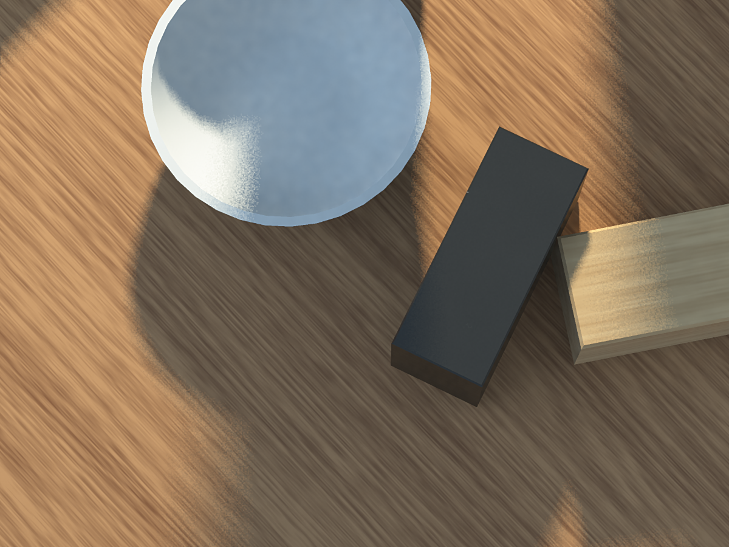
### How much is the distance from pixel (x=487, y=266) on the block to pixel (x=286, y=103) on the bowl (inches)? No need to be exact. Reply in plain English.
A string stretched from pixel (x=487, y=266) on the block to pixel (x=286, y=103) on the bowl would measure 4 inches.

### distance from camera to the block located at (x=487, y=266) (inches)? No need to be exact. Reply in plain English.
The depth at the block located at (x=487, y=266) is 29 inches.

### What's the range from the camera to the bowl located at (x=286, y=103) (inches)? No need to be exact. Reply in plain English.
The bowl located at (x=286, y=103) has a depth from the camera of 31 inches.

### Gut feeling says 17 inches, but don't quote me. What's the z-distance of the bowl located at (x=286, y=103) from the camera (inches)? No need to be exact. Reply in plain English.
The range from the camera to the bowl located at (x=286, y=103) is 31 inches.

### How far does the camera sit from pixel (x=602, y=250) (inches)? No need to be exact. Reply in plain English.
The distance from the camera to pixel (x=602, y=250) is 30 inches.

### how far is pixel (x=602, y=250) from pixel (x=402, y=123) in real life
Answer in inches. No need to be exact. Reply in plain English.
Straight-line distance, pixel (x=402, y=123) to pixel (x=602, y=250): 3 inches.

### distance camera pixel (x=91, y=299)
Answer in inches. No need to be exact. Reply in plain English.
Relative to the camera, pixel (x=91, y=299) sits at a depth of 31 inches.

